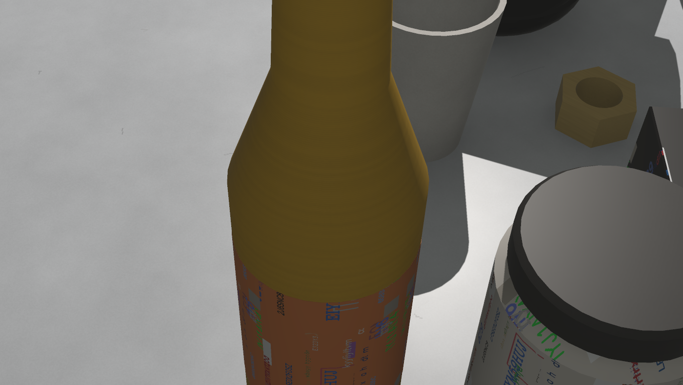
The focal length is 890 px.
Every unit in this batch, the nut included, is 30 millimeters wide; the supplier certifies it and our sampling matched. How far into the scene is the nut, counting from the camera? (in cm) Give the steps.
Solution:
Physical size: about 3.0 cm (from the question)
Edge pixels: (557, 93), (633, 120)
Size in the image = sqrt((633 - 557)^2 + (120 - 93)^2) = 81 px
Depth = focal length * physical size / size in the image = 890 * 3.0 / 81 = 33.0 cm
